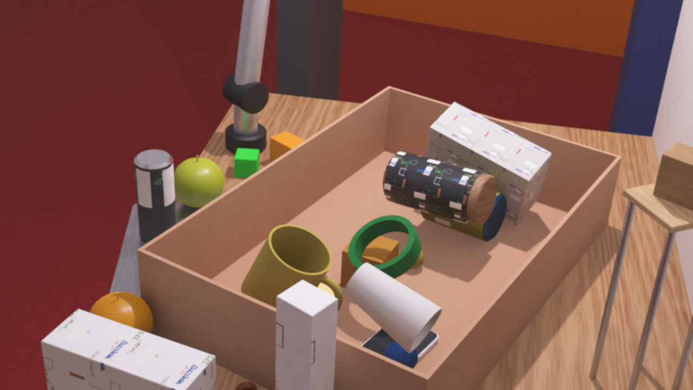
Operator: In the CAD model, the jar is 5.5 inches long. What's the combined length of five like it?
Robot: 27.5 inches
